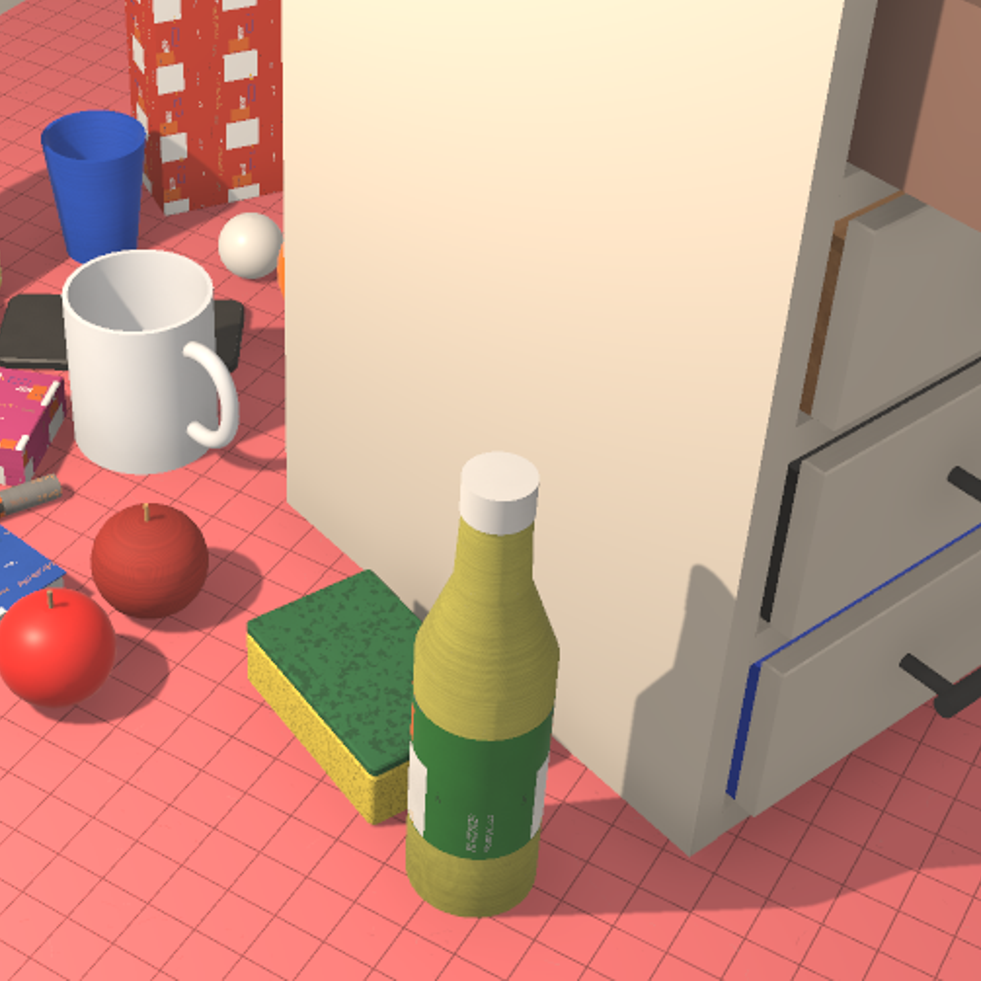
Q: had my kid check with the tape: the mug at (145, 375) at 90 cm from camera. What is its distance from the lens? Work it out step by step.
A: Depth ≈ 90.0 cm, as given
Answer: 90.0 cm
